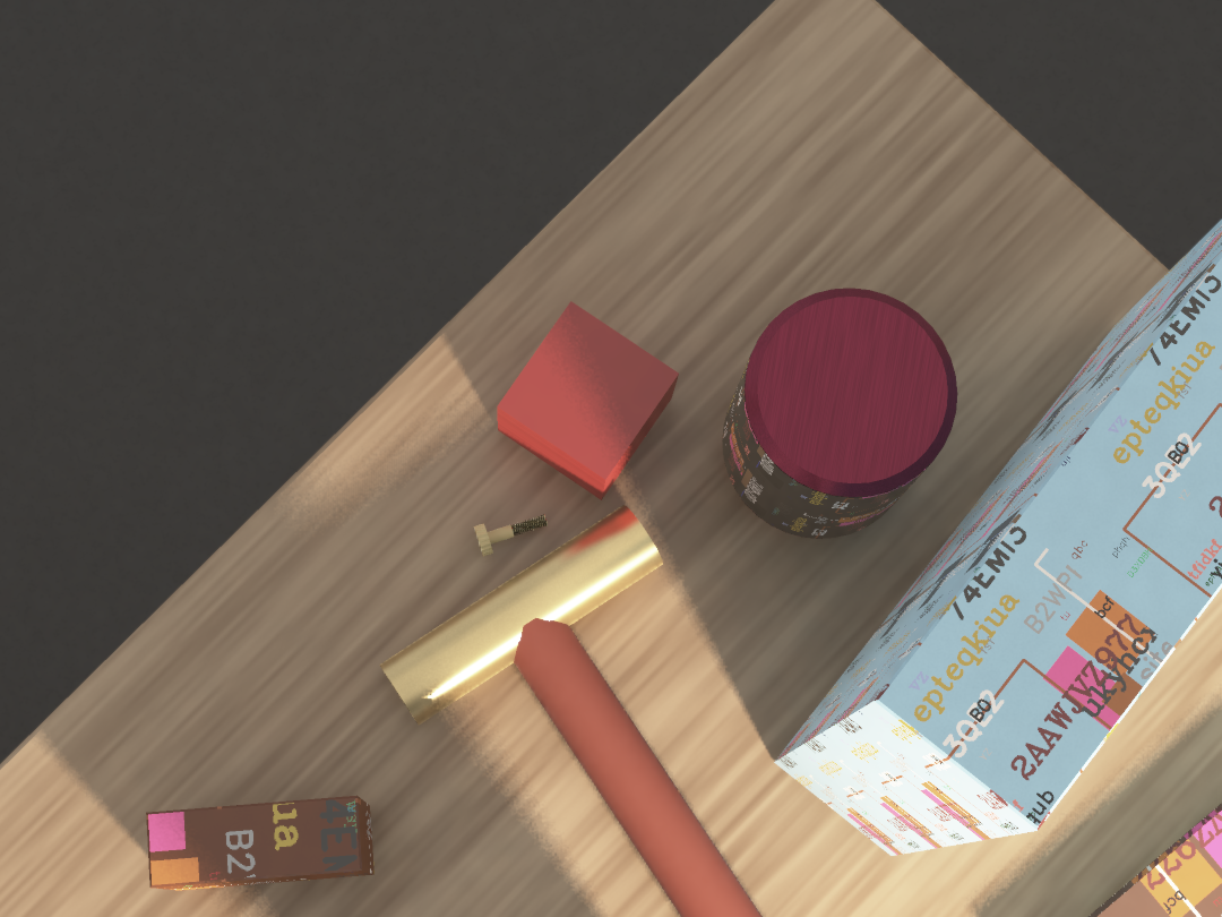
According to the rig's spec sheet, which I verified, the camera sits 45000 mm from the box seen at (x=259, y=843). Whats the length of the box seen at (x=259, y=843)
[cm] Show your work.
45000 mm can't be right, so I'll go by the picture.
Distance from the camera ≈ 92.9 cm
Edges: (148, 852), (371, 834)
Size in the image = √((371 - 148)² + (852 - 834)²) = 224 px
Focal length ≈ 2660 px
Real size = distance from the camera · size in the image / focal length = 92.9 · 224 / 2660 = 7.8 cm
